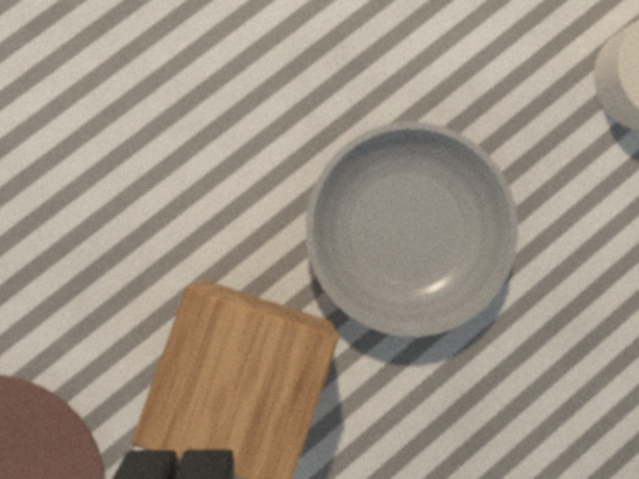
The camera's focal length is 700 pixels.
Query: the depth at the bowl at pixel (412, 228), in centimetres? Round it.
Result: 30 cm
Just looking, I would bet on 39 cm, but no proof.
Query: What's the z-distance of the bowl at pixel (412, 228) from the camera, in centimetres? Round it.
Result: 30 cm
